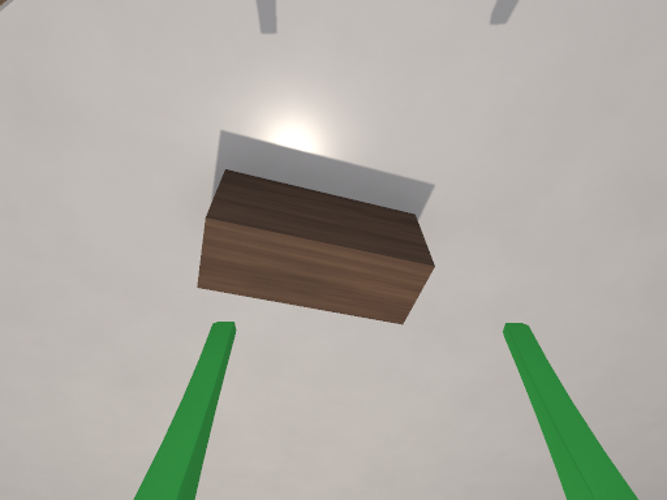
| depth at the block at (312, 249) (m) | 0.218 |
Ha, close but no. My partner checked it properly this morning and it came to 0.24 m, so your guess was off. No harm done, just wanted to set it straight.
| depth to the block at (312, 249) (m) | 0.24 |
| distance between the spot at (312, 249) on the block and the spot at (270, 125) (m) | 0.085 |
